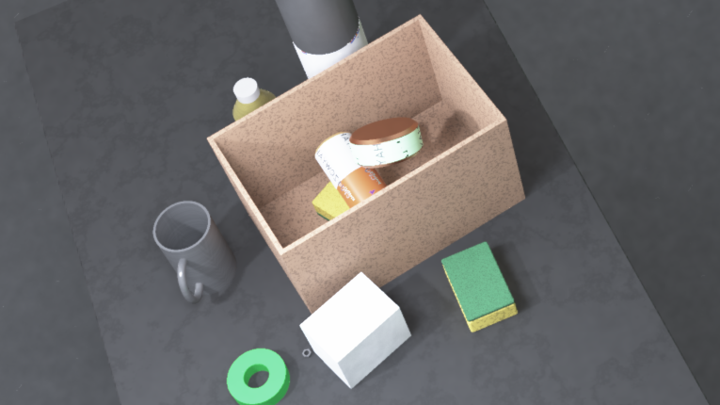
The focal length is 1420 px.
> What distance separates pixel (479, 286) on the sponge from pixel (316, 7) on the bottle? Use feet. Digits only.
1.3
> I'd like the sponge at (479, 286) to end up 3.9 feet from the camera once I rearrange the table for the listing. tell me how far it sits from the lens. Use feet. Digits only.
5.5
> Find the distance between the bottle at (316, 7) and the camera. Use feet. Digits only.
5.5
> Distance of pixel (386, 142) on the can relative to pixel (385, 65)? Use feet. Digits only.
0.5
